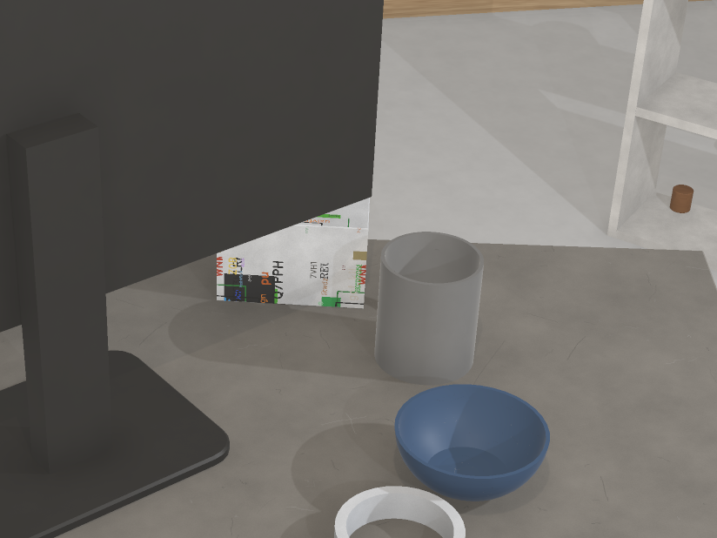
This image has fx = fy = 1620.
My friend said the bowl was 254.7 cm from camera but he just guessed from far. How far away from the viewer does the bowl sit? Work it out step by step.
Physical span: about 11.3 cm
Opposite edges: (397, 442), (548, 442)
Span in the image = 548 - 397 = 151 px
Depth = focal length * physical span / span in the image = 1620 * 11.3 / 151 = 121.2 cm
